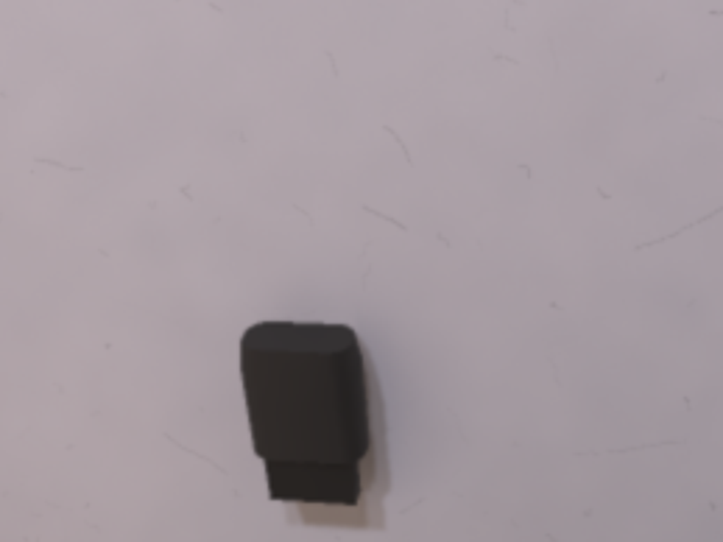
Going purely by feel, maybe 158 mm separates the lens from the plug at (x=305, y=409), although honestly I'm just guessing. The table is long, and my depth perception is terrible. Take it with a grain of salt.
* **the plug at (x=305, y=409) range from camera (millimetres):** 193
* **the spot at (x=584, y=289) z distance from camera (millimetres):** 180
